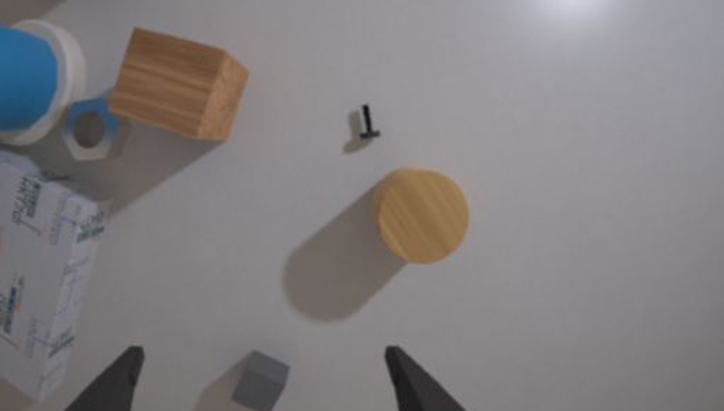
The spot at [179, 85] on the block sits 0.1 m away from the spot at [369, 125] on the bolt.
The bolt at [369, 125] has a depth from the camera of 0.23 m.
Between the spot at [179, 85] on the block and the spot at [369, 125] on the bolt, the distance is 0.1 m.
